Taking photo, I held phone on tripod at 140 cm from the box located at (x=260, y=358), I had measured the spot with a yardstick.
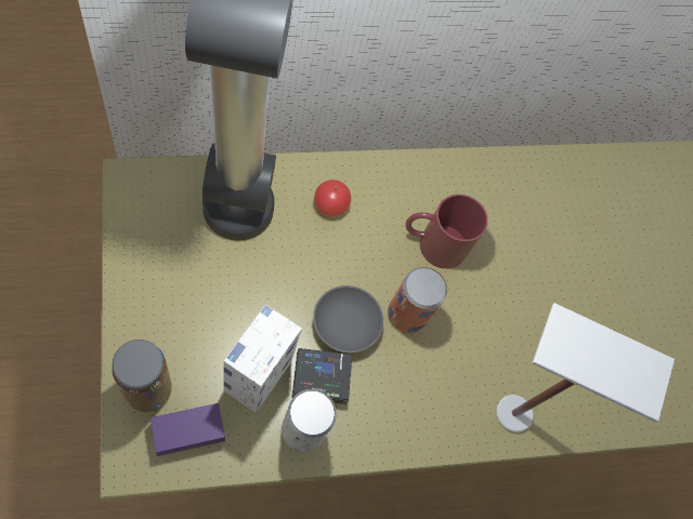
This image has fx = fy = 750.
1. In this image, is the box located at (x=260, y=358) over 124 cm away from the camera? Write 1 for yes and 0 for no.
1
